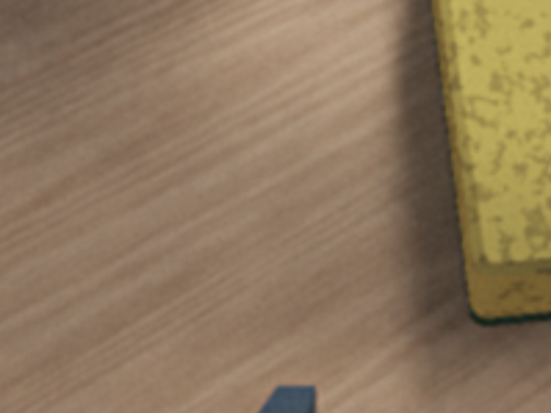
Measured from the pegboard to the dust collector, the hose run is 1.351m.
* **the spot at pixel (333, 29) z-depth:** 0.241m
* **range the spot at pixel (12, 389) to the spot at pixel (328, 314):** 0.065m
